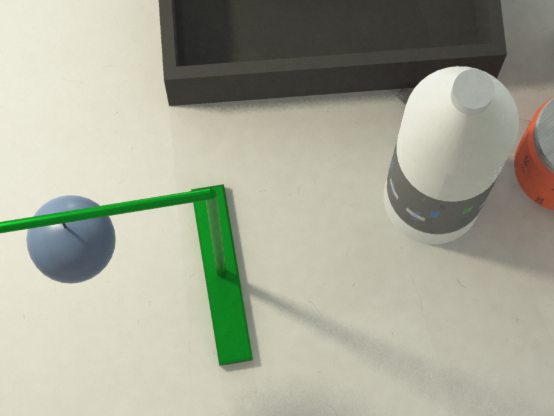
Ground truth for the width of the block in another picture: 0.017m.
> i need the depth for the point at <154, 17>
~1.53m
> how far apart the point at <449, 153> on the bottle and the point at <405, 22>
~0.32m
